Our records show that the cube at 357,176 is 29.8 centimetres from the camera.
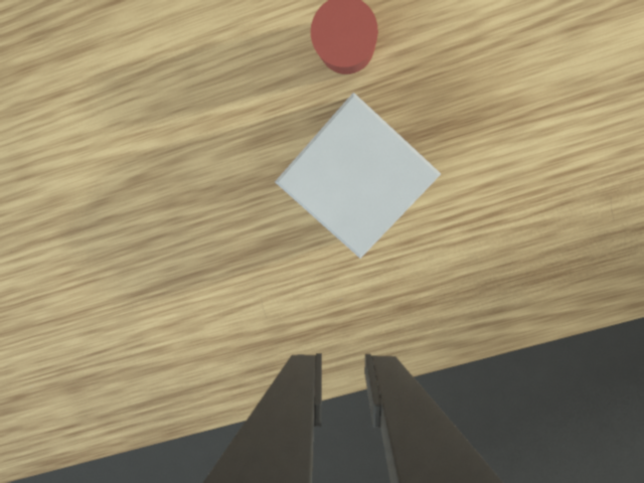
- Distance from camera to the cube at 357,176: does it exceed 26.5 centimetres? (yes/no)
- Yes
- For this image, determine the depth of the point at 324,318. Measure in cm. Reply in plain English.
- The point at 324,318 is at a depth of 38.1 centimetres.
